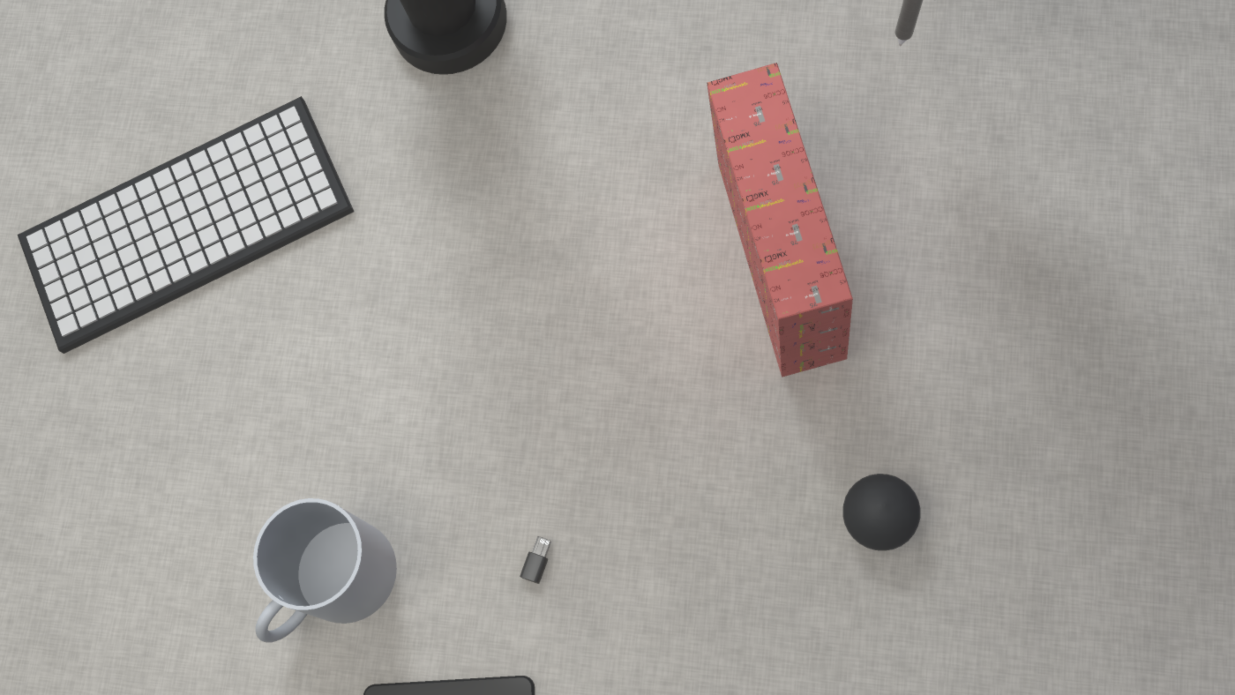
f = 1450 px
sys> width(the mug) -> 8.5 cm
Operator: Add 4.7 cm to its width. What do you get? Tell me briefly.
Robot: It works out to 13.2 cm.
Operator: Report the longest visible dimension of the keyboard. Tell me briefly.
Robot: It's 22.3 cm long.
